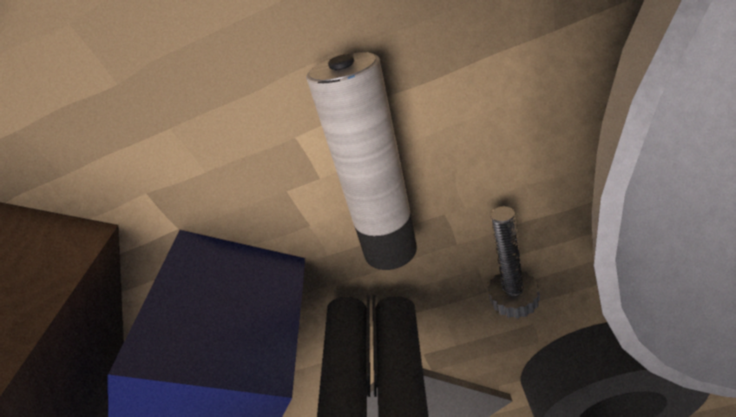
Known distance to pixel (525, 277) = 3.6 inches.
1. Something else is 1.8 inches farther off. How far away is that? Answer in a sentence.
That would be 5.4 inches.
